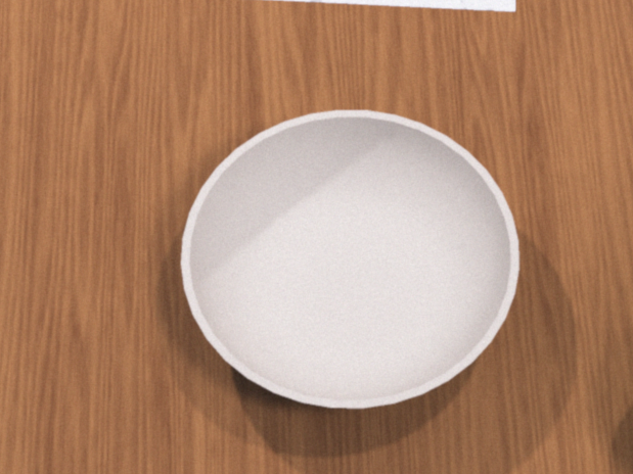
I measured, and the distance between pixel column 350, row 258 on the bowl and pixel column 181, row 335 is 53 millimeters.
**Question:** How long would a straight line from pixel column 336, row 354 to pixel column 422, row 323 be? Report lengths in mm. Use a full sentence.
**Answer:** Taking depth into account, pixel column 336, row 354 and pixel column 422, row 323 are 26 millimeters apart.

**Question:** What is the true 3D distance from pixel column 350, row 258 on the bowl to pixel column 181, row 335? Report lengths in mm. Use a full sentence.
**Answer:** Between pixel column 350, row 258 on the bowl and pixel column 181, row 335, the distance is 53 millimeters.

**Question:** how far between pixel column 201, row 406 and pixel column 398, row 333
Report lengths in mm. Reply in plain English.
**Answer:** Straight-line distance, pixel column 201, row 406 to pixel column 398, row 333: 59 millimeters.

